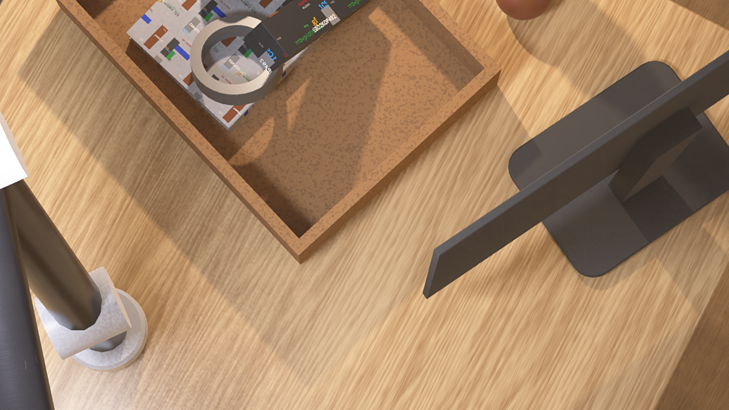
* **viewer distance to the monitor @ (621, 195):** 2.12 meters
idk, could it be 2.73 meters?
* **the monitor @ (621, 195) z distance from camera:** 2.12 meters
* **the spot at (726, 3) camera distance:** 3.1 meters
